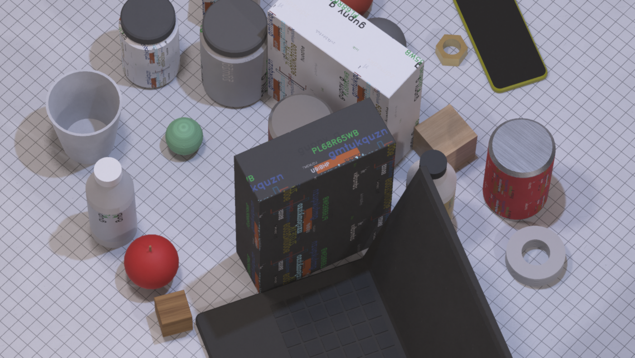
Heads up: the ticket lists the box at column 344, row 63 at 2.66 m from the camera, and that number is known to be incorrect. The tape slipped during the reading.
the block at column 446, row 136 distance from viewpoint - 3.31 m
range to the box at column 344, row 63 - 3.2 m
